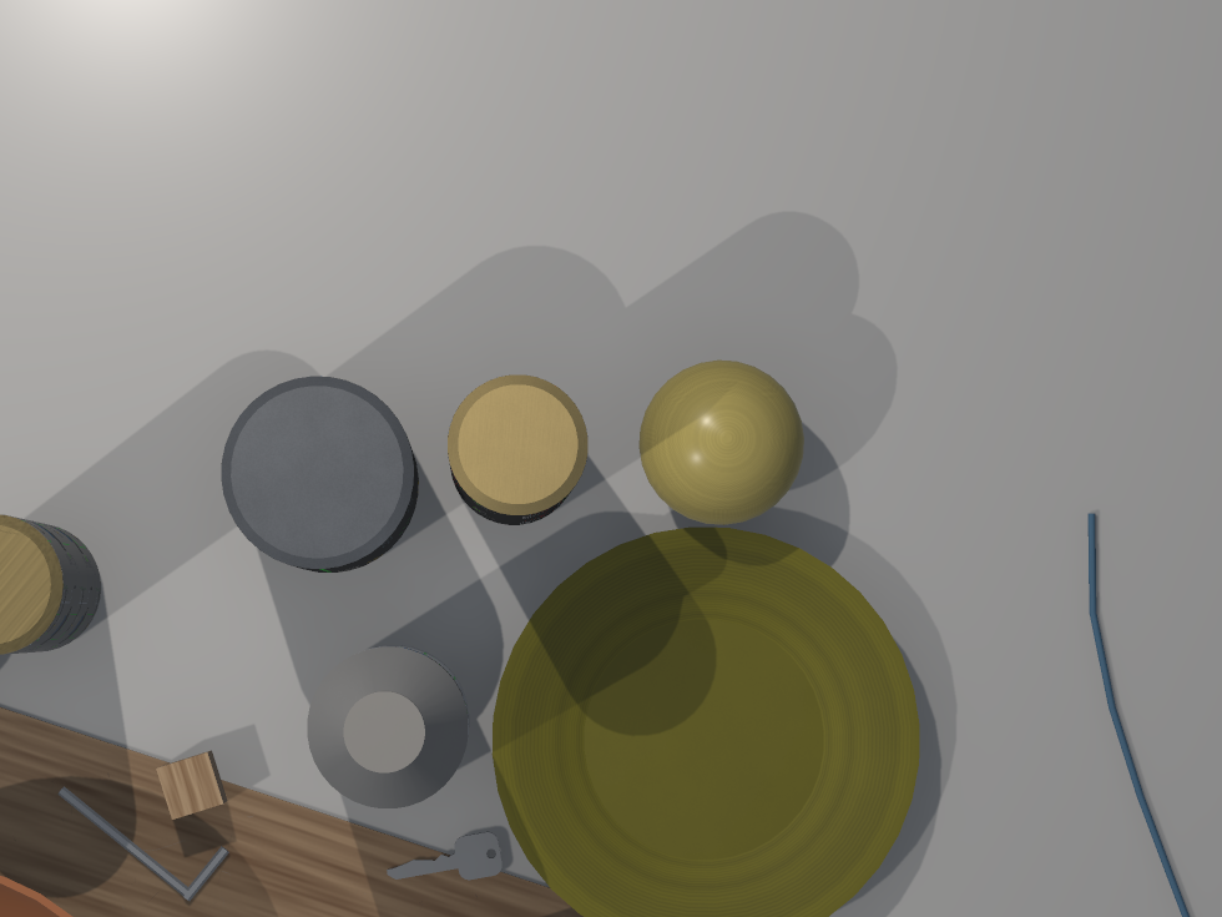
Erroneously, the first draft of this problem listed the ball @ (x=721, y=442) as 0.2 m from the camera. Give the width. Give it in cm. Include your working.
Distance from the camera ≈ 131.9 cm
Edge pixels: (663, 500), (779, 385)
Apparent size = √((779 - 663)² + (500 - 385)²) = 163 px
Focal length ≈ 3290 px
True size = distance from the camera · apparent size / focal length = 131.9 · 163 / 3290 = 6.5 cm
